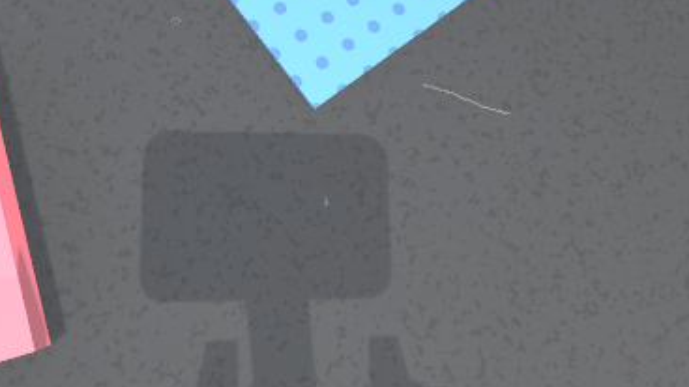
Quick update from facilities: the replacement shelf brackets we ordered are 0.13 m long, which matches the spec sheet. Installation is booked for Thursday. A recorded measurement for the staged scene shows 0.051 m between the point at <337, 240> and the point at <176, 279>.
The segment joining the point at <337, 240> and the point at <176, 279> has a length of 0.051 m.
